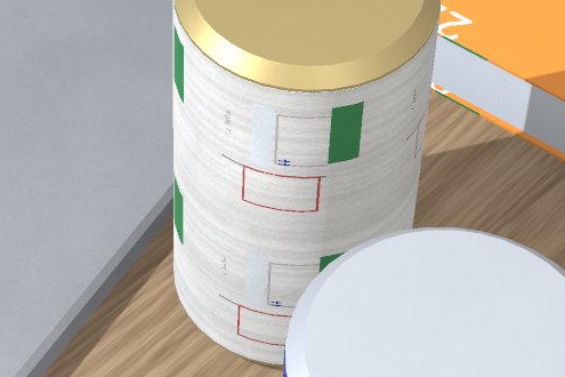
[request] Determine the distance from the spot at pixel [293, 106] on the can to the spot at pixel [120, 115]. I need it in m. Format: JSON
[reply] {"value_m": 0.138}
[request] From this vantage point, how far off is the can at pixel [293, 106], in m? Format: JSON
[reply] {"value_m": 0.54}
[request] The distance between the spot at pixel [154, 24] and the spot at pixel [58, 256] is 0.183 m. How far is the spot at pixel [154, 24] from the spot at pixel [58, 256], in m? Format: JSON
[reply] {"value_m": 0.183}
